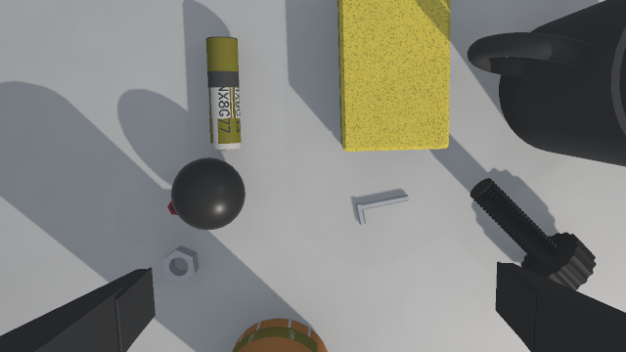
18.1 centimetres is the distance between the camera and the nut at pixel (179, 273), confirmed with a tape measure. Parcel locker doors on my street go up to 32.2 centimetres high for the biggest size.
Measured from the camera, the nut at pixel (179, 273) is 18.1 centimetres away.
